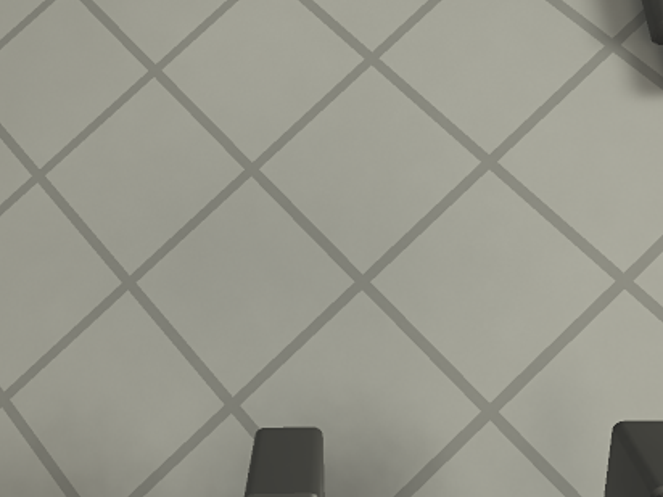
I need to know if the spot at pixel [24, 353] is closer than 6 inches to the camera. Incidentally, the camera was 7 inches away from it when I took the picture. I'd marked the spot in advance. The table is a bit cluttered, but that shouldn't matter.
No.
